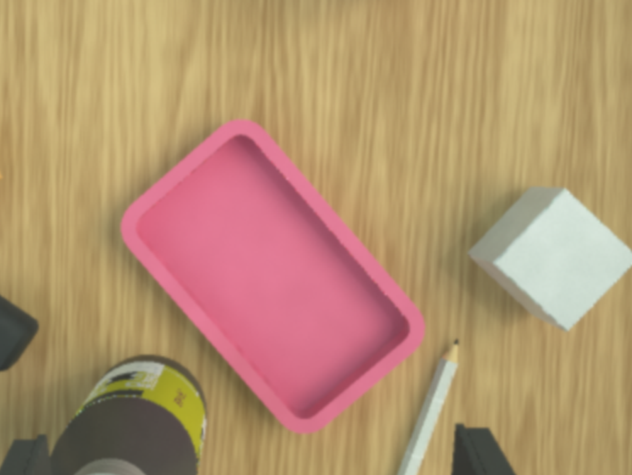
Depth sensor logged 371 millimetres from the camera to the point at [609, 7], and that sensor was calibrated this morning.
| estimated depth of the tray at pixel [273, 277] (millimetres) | 365 |
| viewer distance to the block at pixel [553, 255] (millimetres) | 336 |
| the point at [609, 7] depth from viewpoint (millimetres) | 371 |
